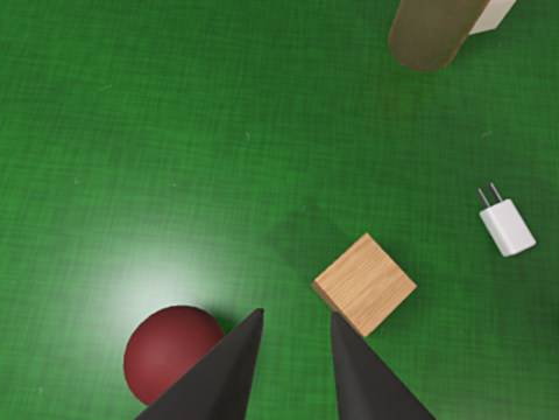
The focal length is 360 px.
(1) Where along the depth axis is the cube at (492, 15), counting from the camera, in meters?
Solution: 0.341 meters
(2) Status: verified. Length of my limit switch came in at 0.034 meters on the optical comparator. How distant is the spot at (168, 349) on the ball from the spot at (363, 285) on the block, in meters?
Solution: 0.131 meters
